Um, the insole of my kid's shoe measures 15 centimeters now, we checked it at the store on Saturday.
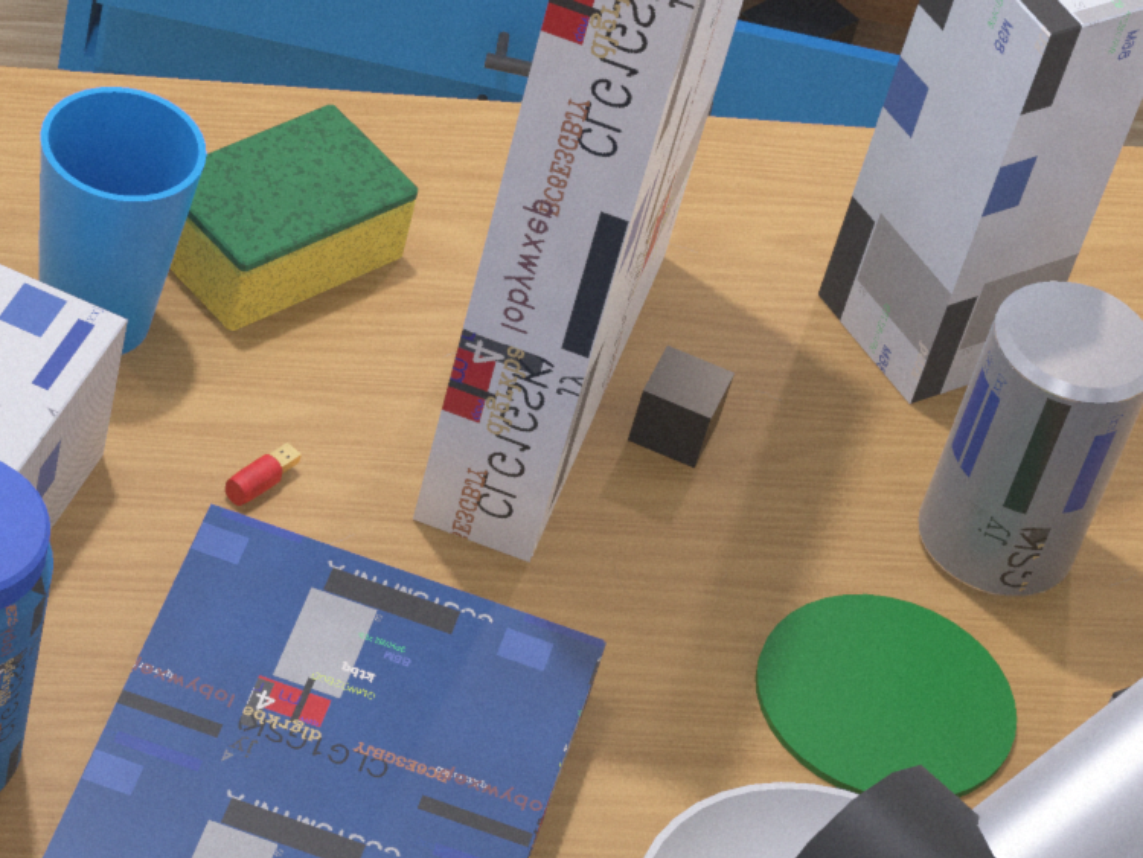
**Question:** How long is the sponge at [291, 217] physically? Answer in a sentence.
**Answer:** I'd put the sponge at [291, 217] at 10 centimeters.

